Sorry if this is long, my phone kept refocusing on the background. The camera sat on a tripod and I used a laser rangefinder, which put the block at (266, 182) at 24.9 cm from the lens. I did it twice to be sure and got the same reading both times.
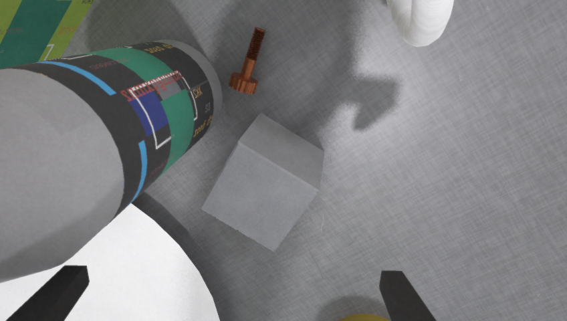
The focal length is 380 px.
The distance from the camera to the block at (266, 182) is 24.9 cm.
